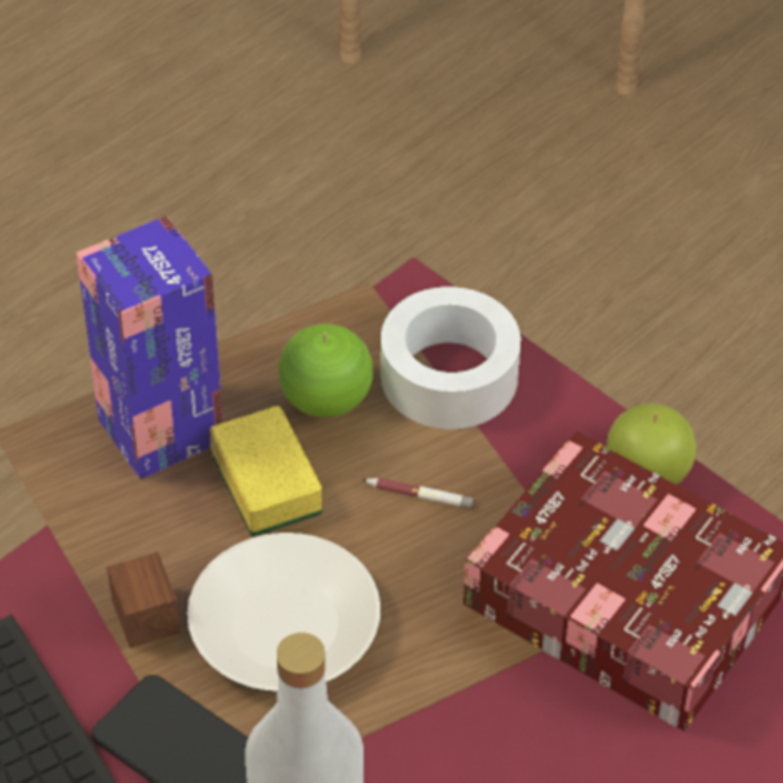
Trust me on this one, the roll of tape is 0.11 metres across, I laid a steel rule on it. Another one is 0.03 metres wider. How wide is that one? 0.14 metres
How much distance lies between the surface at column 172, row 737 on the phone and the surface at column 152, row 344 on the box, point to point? 0.29 metres
